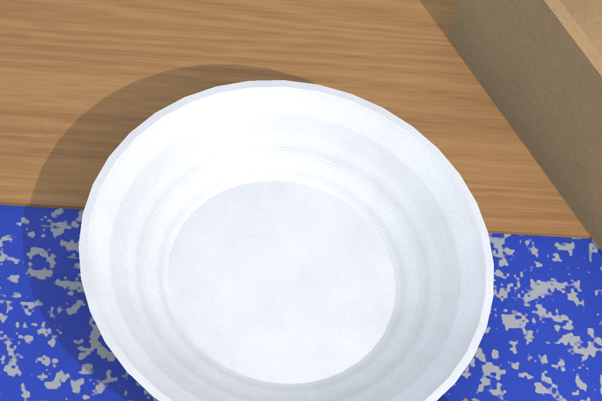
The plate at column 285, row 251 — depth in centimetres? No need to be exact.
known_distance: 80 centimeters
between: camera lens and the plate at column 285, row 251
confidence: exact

80 centimeters

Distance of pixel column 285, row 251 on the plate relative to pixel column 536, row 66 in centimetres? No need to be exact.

around 12 centimeters

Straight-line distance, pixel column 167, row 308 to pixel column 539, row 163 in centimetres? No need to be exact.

around 17 centimeters

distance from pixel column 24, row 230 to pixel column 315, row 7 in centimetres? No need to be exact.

around 16 centimeters

